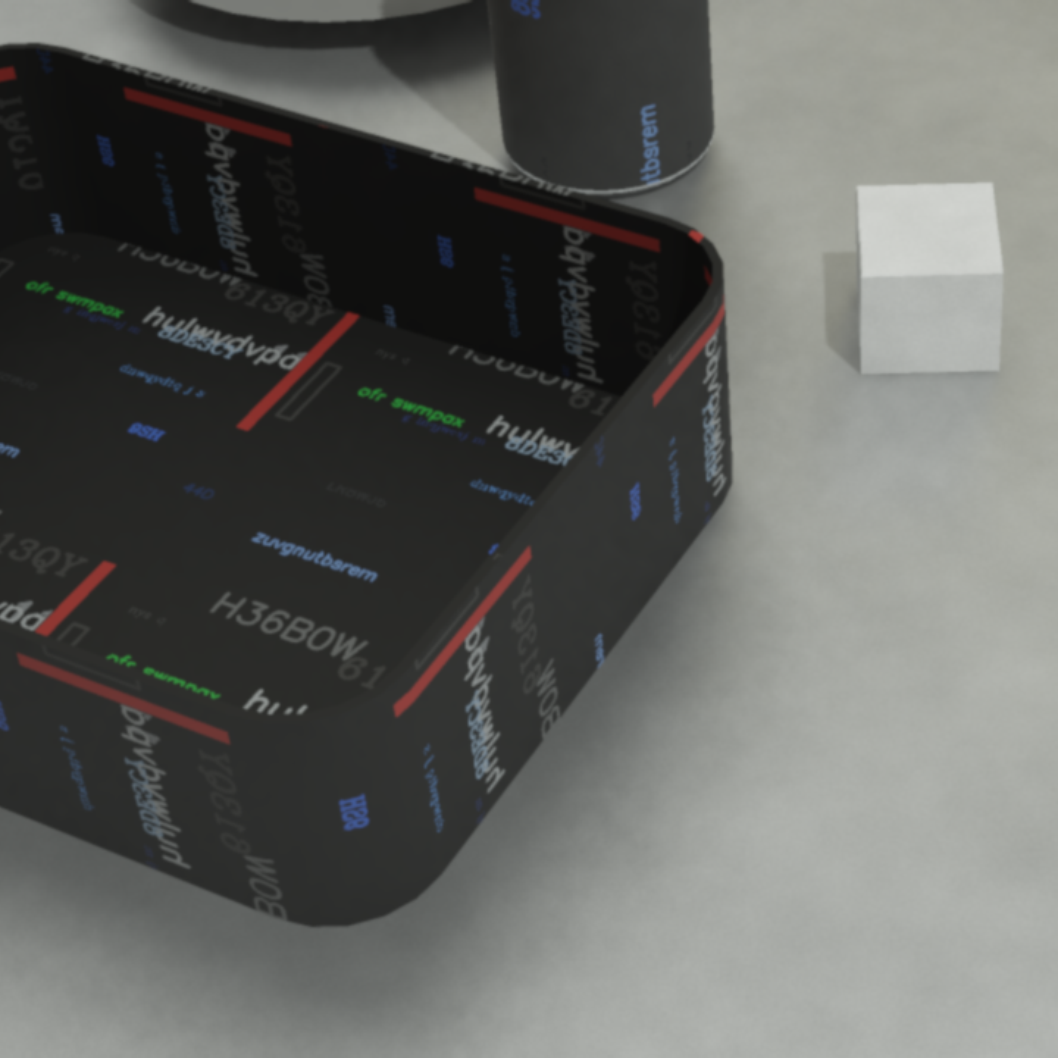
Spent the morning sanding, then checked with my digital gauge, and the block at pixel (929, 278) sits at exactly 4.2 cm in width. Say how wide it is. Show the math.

Real size ~ 4.2 cm (your figure)
There's nothing to calculate: the width is 4.2 cm.
